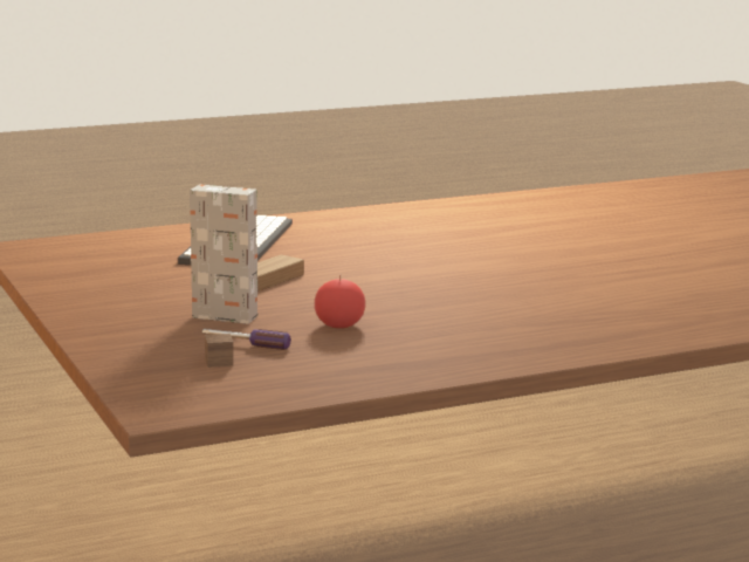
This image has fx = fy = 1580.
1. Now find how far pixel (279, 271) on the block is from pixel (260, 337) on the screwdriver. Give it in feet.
Just about 1.1ft.
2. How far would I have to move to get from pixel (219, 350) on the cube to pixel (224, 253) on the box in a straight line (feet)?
Around 0.7ft.
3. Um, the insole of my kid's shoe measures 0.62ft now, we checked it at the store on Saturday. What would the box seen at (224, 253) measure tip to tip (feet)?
Roughly 0.7ft at its longest.
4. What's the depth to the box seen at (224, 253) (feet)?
It's 7.8ft away.
